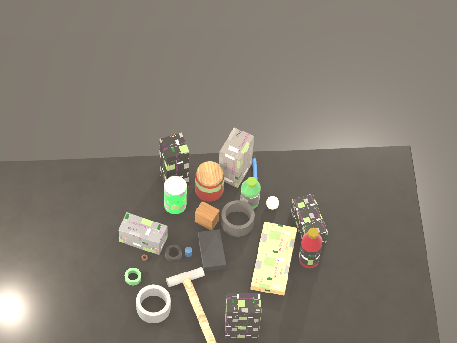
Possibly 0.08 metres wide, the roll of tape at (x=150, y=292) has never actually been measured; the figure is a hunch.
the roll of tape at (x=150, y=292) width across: 0.1 metres.
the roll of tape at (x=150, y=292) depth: 4.43 metres.
